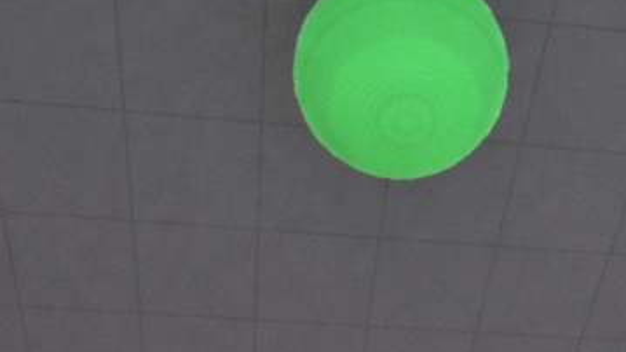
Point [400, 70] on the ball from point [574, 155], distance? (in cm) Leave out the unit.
9.9
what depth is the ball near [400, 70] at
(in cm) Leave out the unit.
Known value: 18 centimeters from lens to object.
18
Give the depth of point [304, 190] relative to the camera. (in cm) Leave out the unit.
26.6
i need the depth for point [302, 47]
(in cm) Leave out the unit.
19.8
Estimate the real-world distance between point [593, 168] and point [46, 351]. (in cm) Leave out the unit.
21.7
